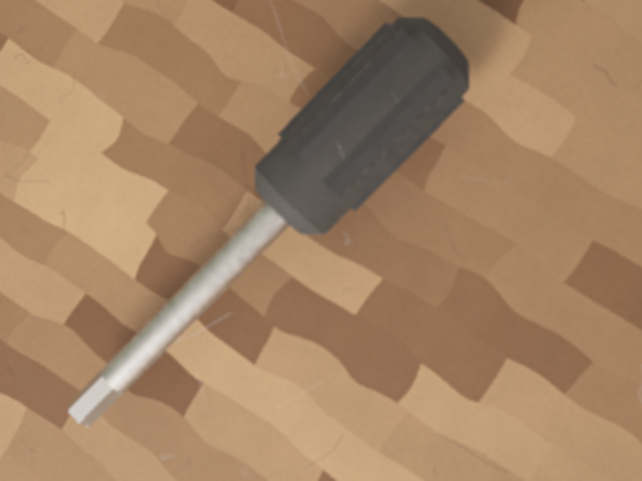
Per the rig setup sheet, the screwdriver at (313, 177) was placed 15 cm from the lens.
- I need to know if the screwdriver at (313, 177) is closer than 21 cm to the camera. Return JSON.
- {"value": true}
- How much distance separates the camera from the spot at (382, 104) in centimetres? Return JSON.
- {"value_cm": 14.9}
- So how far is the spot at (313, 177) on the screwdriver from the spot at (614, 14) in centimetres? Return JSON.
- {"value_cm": 6.7}
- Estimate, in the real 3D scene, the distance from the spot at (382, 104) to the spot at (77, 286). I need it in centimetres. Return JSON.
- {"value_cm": 7.7}
